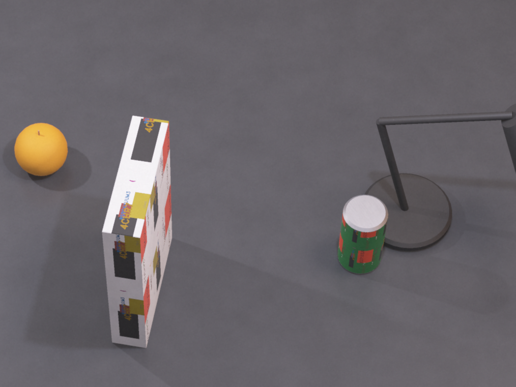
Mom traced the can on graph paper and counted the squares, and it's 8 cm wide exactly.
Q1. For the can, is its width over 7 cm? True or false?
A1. true

